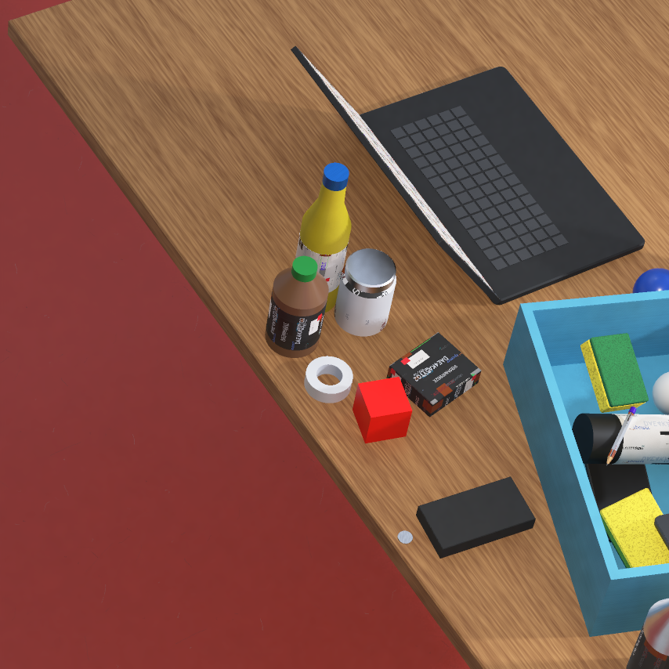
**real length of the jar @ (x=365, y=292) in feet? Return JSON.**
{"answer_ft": 0.4}

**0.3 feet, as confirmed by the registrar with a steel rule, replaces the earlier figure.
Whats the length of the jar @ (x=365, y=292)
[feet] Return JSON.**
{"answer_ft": 0.3}

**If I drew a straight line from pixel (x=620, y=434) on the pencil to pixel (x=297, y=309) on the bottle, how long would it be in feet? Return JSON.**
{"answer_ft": 1.1}

